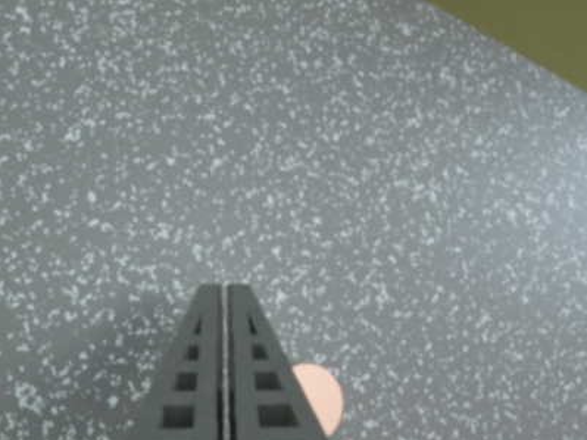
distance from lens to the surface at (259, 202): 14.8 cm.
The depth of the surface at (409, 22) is 17.4 cm.
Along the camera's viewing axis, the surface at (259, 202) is 14.8 cm out.
